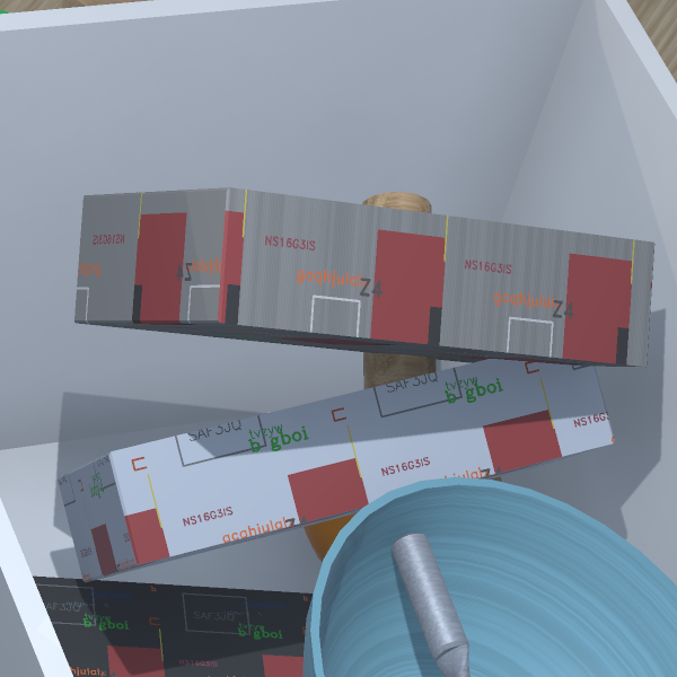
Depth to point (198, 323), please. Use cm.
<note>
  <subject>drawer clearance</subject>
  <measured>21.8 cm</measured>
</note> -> about 114 cm
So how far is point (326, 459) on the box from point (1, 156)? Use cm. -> about 15.4 cm
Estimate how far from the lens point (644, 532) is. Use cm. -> about 131.7 cm
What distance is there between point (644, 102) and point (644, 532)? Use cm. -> about 15.5 cm
